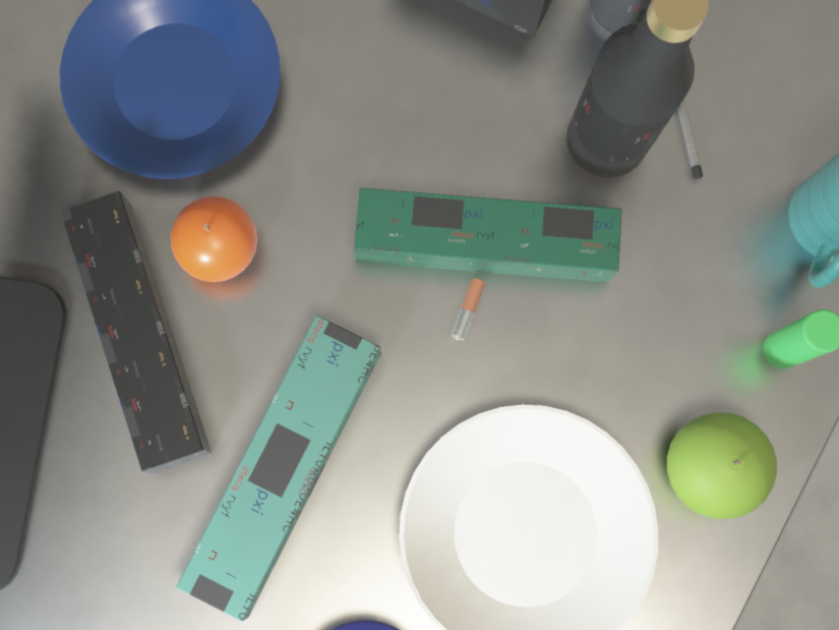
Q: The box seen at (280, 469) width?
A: Probably around 5.1 cm.
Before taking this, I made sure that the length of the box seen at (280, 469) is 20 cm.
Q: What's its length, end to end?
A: 20 cm end to end.
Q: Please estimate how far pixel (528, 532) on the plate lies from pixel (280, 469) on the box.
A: I get 17.5 cm.
